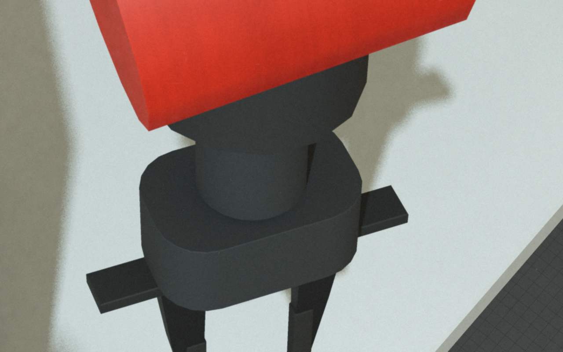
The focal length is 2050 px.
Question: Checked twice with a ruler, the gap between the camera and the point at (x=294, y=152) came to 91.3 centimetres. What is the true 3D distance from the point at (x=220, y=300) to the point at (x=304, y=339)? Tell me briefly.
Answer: Straight line: 11.1 centimetres.

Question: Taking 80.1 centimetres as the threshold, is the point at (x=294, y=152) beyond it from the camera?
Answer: yes

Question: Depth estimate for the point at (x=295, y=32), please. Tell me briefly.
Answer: 79.7 centimetres.

